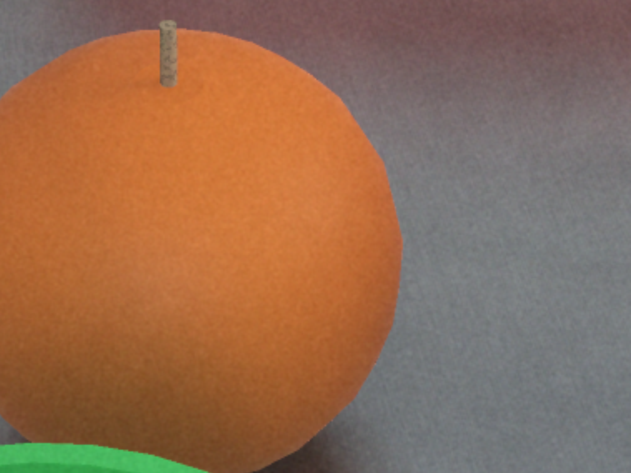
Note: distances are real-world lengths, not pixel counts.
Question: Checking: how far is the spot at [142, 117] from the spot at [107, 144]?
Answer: 0.007 meters

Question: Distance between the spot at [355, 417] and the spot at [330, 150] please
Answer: 0.059 meters

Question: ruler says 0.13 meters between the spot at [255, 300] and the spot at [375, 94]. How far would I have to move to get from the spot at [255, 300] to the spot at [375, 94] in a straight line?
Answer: 0.13 meters

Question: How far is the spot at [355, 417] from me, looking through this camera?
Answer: 0.358 meters

